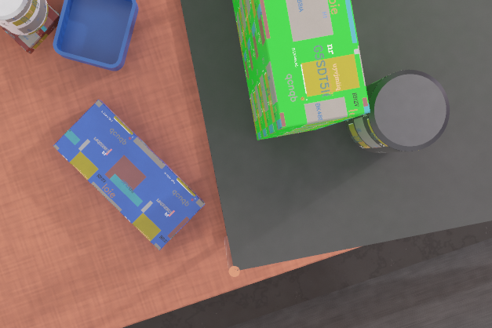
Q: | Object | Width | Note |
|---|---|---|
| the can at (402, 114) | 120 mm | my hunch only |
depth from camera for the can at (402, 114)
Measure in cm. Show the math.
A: True size ≈ 6.3 cm
Edge pixels: (381, 79), (415, 150)
Apparent size = sqrt((415 - 381)^2 + (150 - 79)^2) = 79 px
Focal length ≈ 810 px
Depth = focal length * true size / apparent size = 810 * 6.3 / 79 = 64.6 cm
